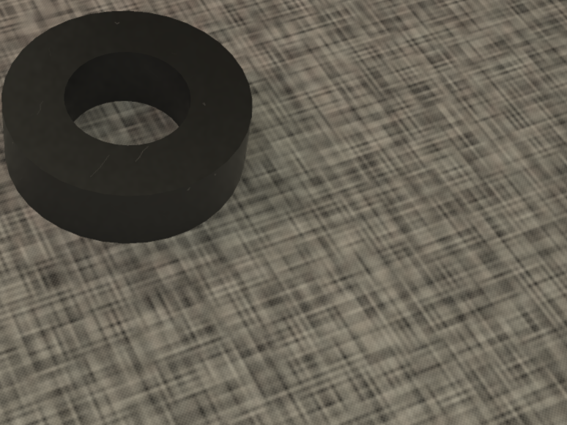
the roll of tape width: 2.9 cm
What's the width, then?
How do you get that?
True span ~ 2.9 cm, as given
There's nothing to calculate: the width is 2.9 cm.
